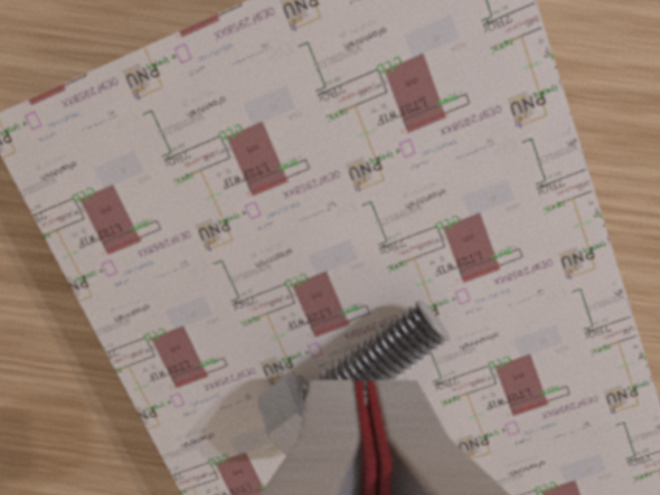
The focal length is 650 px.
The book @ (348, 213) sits 20.5 centimeters from the camera.
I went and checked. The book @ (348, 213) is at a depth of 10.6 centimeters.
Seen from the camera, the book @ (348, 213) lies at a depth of 10.6 centimeters.
